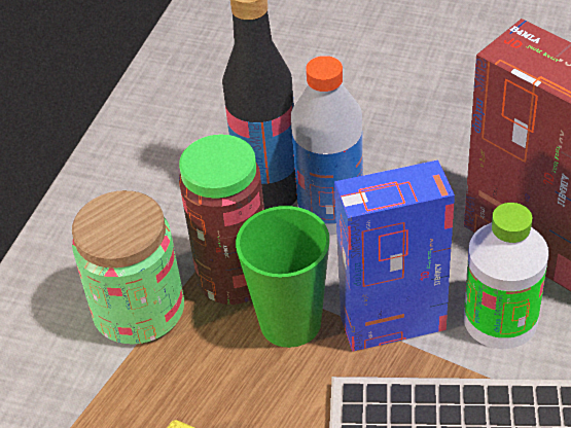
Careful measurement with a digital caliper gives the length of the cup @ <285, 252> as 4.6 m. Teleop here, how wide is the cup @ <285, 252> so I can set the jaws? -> Around 2.5 in.
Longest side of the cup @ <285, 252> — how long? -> 4.6 m can't be right. It looks like about 4.6 in.
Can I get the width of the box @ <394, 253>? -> Around 3.4 in.
